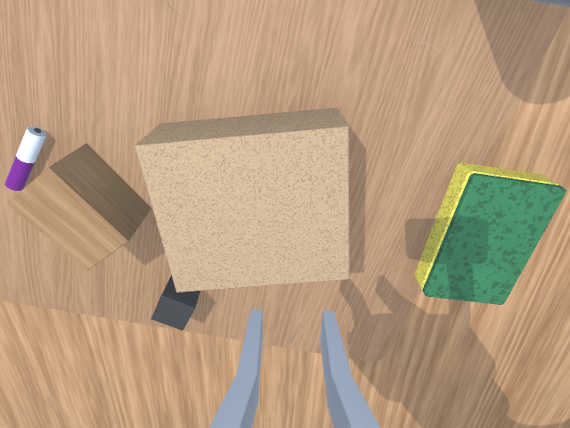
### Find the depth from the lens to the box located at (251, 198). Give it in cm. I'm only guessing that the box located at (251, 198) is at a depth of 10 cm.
About 20 cm

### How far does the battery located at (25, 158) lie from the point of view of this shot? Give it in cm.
About 23 cm

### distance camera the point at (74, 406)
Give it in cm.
About 35 cm

